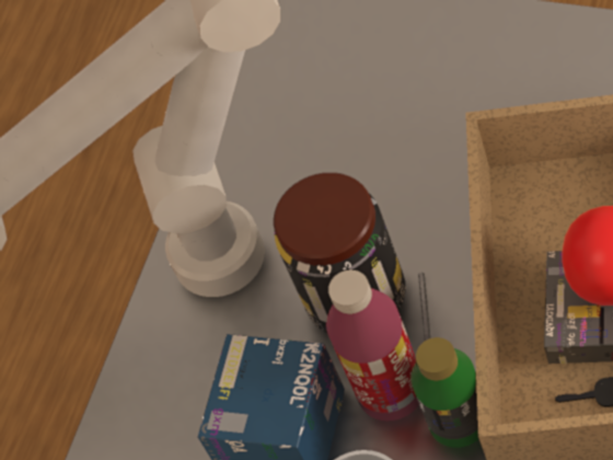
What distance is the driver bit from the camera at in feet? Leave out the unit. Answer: 5.6
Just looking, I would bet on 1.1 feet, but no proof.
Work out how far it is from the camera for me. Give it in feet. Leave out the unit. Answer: 5.6
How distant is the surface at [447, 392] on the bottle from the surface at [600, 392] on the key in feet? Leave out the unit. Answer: 0.5
